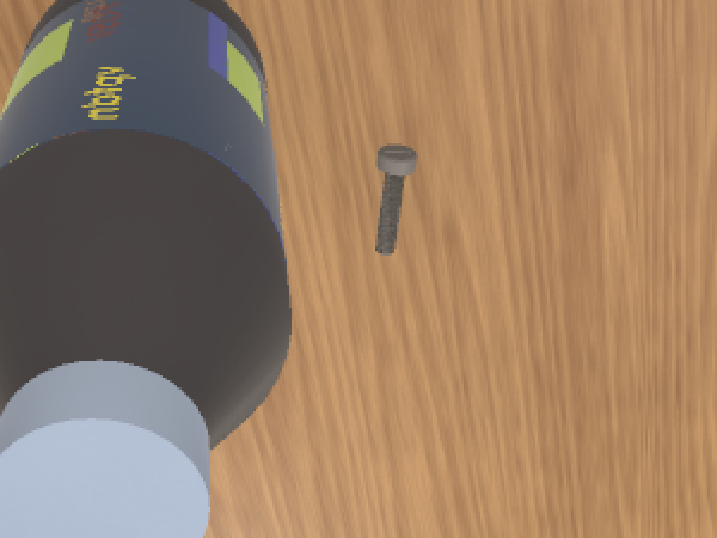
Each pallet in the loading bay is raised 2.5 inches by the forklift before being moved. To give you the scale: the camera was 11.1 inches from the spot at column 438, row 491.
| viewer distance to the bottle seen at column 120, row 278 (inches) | 5.3 |
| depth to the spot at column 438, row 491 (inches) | 11.1 |
